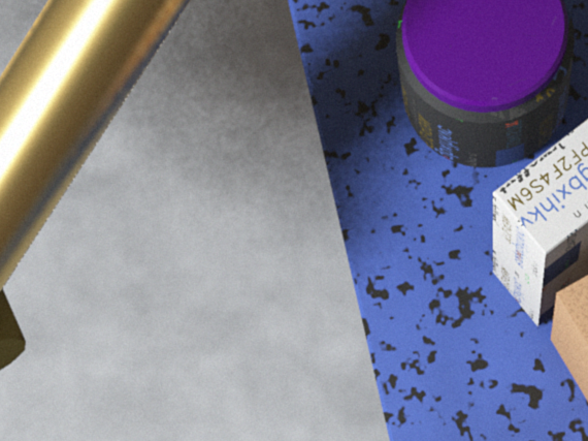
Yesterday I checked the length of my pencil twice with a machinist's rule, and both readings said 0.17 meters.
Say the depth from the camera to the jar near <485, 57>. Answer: approx. 1.158 meters
